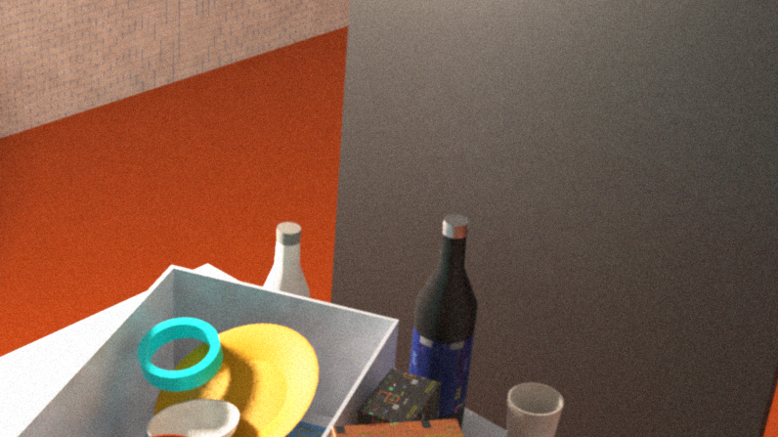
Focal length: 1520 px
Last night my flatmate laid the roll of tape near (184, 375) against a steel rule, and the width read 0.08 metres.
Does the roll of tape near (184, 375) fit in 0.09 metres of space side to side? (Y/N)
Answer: Y
